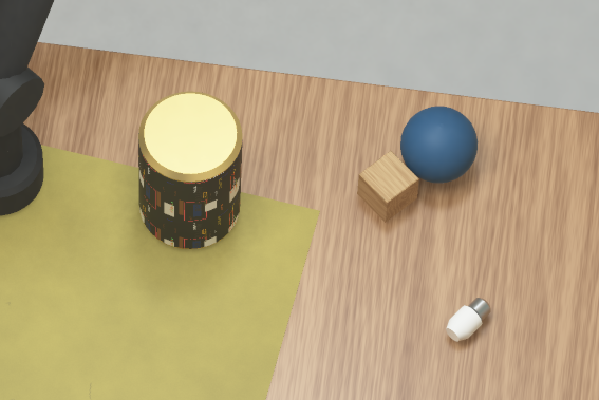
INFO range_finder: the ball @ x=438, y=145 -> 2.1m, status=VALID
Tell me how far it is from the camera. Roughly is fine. 2.1m
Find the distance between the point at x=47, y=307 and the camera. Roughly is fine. roughly 2.1m
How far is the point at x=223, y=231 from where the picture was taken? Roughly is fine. roughly 2.1m
